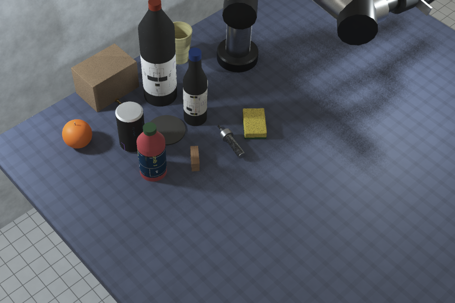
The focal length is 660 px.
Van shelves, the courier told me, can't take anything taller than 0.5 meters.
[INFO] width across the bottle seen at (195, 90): 0.06 meters
